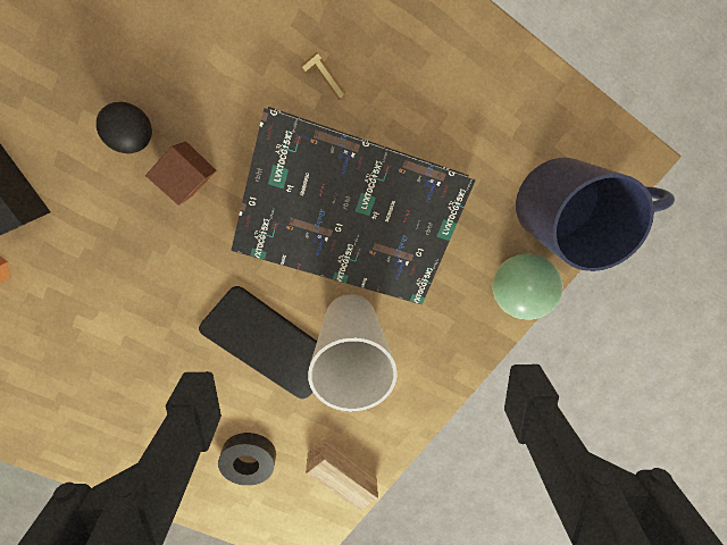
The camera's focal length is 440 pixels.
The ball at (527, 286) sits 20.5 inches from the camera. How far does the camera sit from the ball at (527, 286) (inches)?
20.5 inches
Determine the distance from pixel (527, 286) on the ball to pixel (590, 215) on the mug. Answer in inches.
5.5 inches
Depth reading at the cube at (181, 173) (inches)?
19 inches
